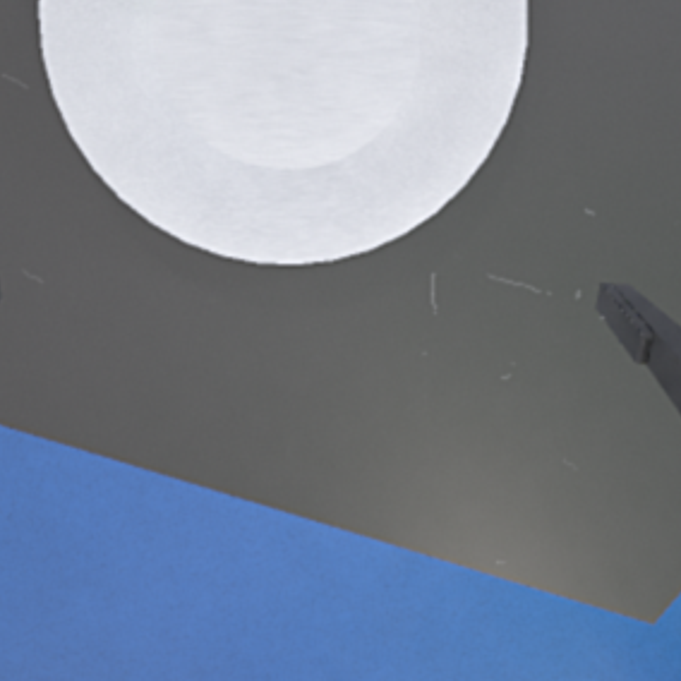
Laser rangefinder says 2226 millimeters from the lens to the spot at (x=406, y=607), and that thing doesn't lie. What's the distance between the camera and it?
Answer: 2226 millimeters.
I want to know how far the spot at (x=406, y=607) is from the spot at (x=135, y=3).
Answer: ~2090 millimeters.
